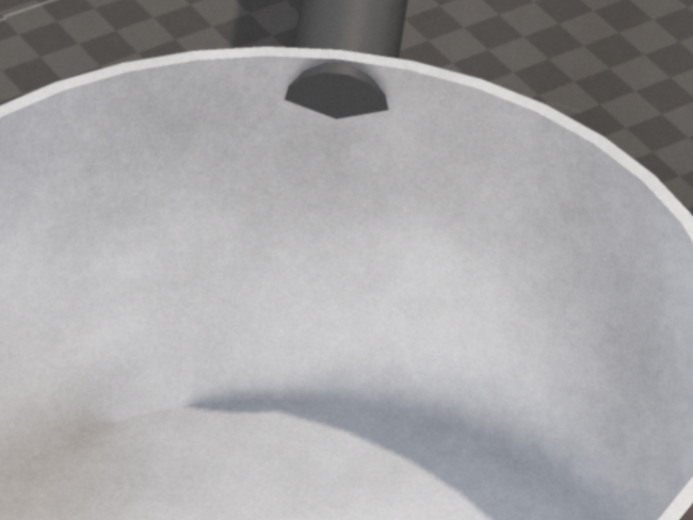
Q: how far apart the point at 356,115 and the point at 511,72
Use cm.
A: 15.4 cm
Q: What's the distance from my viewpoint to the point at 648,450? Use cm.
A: 71.7 cm
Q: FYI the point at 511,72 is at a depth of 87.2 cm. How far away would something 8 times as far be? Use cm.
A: 697.6 cm
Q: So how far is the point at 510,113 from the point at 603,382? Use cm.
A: 6 cm
